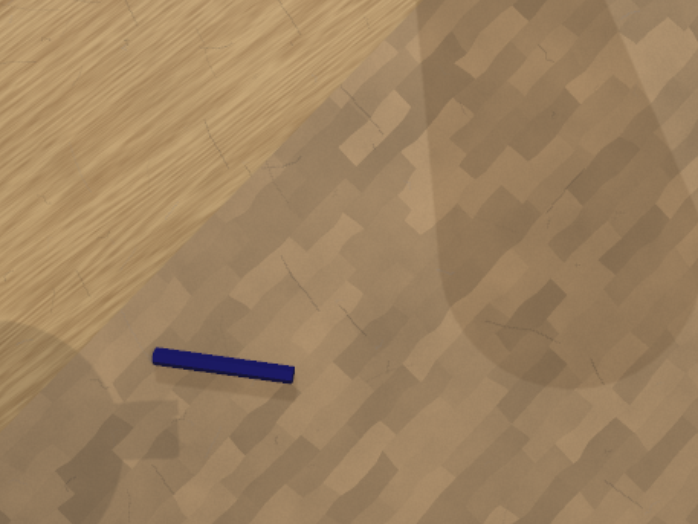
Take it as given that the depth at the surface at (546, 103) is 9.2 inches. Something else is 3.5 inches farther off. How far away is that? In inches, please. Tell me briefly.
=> That would be 12.7 inches.
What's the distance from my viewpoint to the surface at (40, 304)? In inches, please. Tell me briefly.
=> The distance from the camera to the surface at (40, 304) is 9.4 inches.
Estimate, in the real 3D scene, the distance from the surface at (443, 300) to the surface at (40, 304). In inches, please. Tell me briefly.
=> From the surface at (443, 300) to the surface at (40, 304) it is 4.6 inches.
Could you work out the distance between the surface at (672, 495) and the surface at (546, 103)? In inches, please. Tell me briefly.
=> A string stretched from the surface at (672, 495) to the surface at (546, 103) would measure 4.8 inches.
